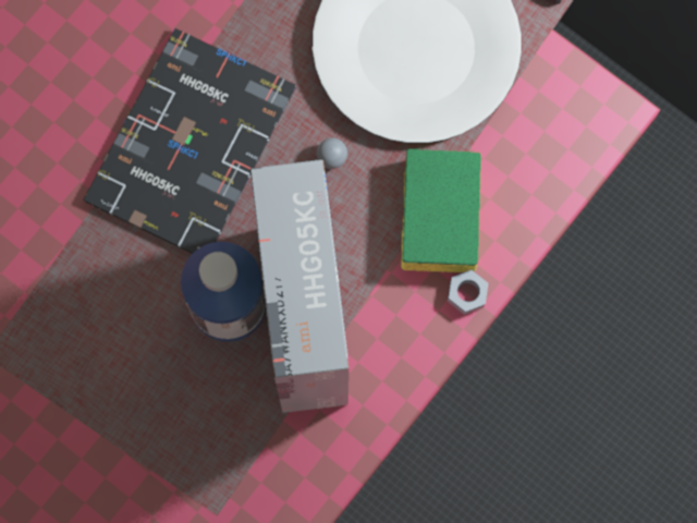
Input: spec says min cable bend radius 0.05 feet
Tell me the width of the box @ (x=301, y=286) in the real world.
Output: roughly 0.2 feet
